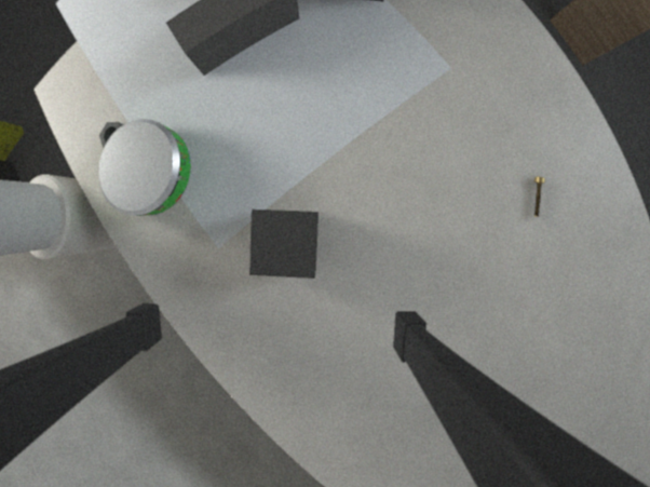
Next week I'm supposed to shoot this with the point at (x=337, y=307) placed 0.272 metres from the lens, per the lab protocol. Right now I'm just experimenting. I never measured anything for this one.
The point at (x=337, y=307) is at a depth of 0.298 metres.
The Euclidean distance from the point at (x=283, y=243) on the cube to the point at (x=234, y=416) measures 0.681 metres.
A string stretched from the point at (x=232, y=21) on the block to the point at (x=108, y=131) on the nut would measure 0.161 metres.
